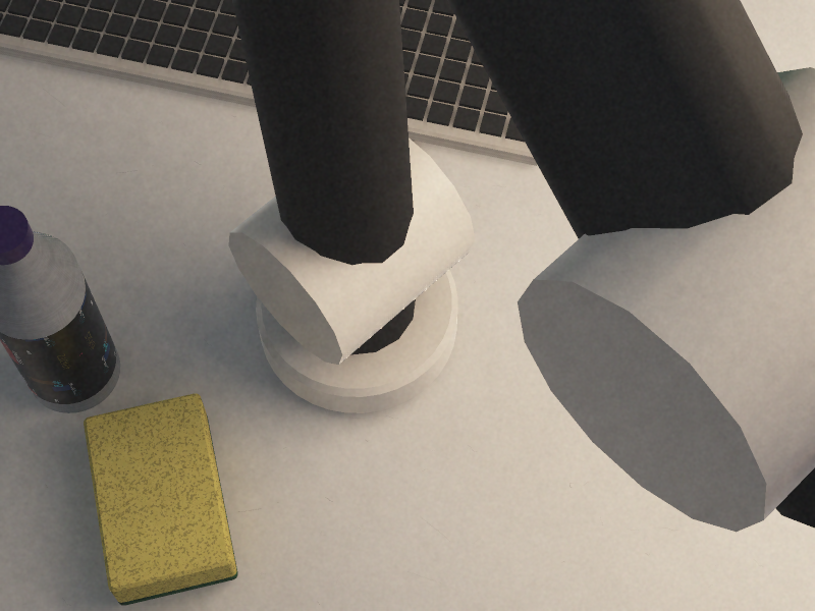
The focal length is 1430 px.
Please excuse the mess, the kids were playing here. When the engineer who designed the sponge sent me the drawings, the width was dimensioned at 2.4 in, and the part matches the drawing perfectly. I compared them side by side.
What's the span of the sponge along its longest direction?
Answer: 3.7 in.
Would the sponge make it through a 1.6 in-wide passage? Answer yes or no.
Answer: no
